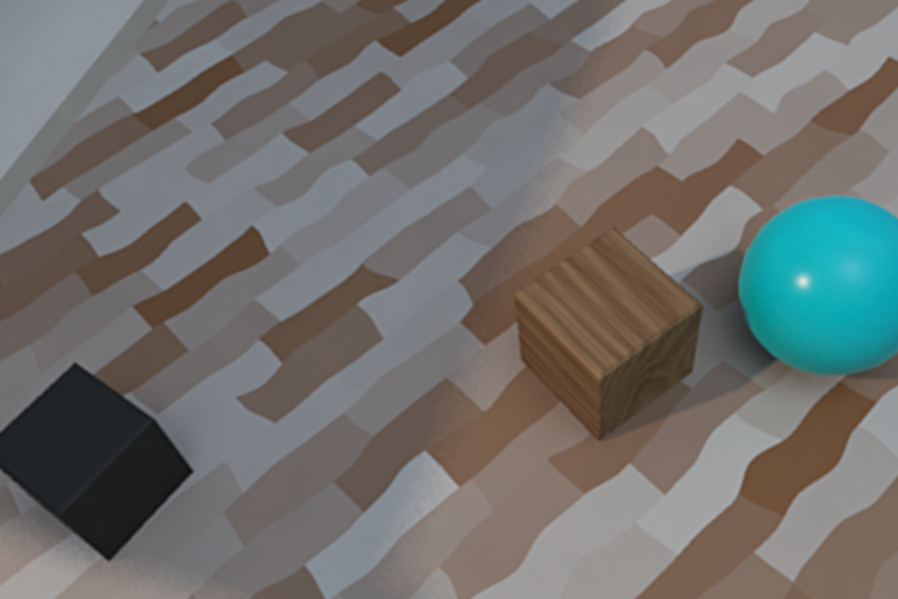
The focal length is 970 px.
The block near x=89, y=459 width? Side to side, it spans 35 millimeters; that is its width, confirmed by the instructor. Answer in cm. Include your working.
Real span = 3.5 cm (given)
So the width is 3.5 cm.
